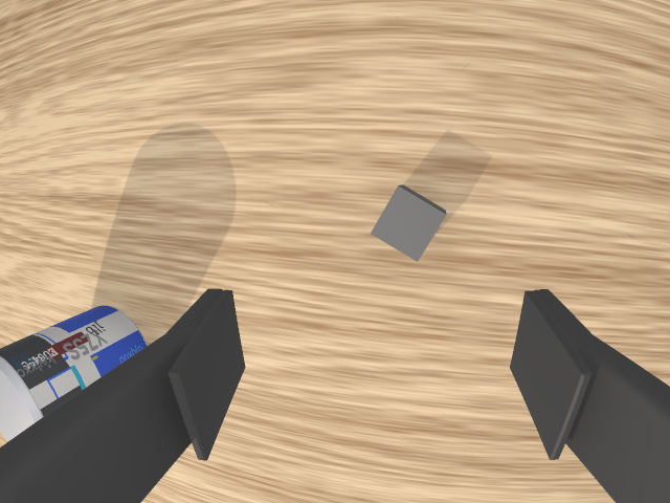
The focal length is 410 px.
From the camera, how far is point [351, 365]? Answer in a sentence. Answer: The range from the camera to point [351, 365] is 9.1 in.
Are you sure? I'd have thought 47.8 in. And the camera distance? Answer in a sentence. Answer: The distance from the camera to point [351, 365] is 9.1 in.
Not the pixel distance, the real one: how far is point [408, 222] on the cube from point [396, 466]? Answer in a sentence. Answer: In the real scene, point [408, 222] on the cube and point [396, 466] are separated by 6.4 in, point to point.
